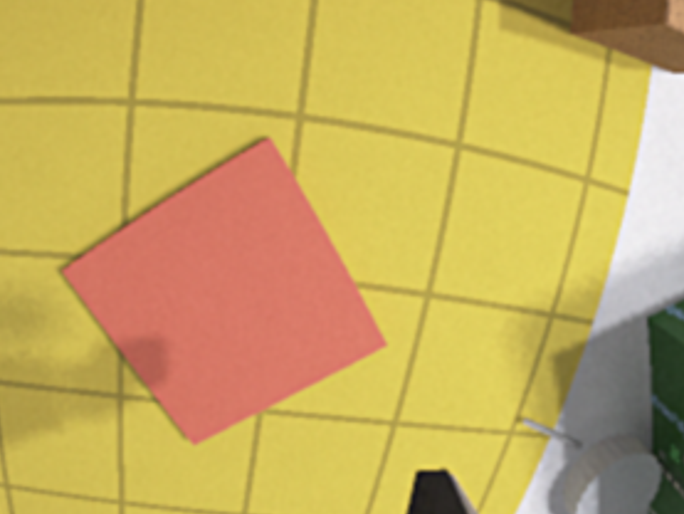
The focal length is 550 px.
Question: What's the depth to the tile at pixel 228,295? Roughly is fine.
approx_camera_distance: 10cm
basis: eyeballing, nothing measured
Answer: Roughly 19cm.

